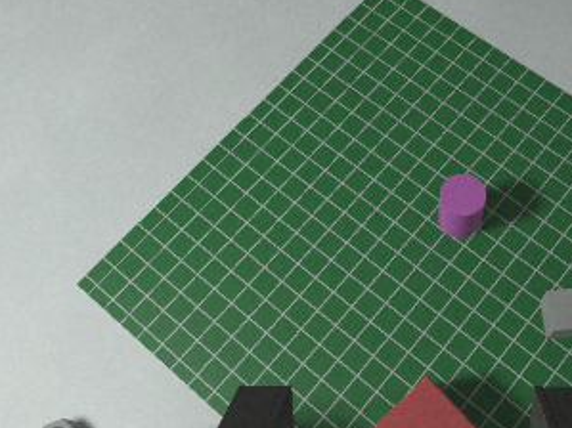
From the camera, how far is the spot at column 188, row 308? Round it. 40cm
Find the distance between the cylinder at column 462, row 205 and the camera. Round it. 35cm
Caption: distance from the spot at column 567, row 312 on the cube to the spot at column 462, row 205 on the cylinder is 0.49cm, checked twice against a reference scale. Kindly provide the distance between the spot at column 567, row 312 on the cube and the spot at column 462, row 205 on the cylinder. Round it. 0.49cm can't be right. It looks like about 8cm.
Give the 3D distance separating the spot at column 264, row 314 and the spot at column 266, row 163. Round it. 10cm
